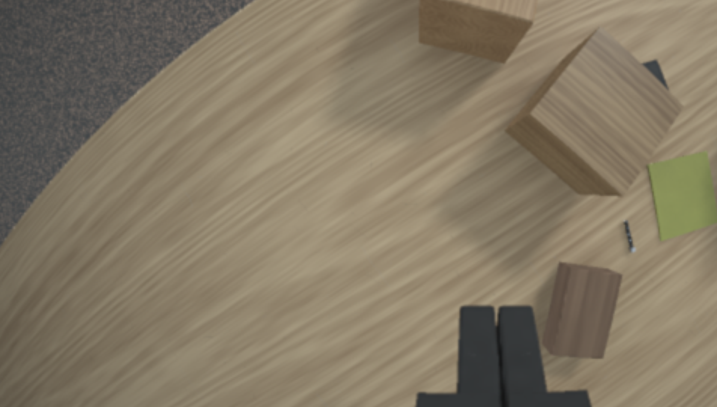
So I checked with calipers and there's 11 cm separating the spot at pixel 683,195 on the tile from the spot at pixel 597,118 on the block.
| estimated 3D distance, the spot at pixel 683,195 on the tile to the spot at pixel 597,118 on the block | 11 cm. |
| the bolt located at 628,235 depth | 21.9 cm. |
